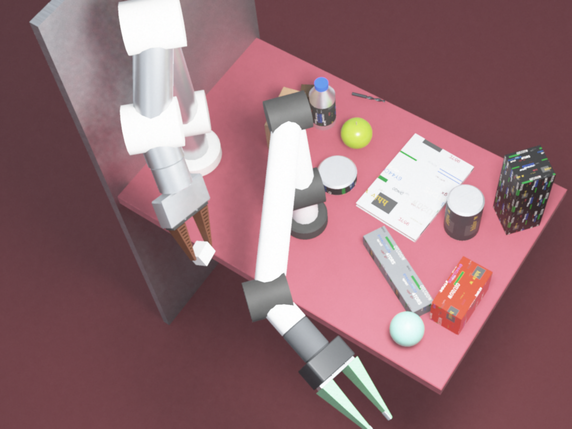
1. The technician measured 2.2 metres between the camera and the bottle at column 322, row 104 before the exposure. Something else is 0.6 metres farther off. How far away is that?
That would be 2.8 metres.
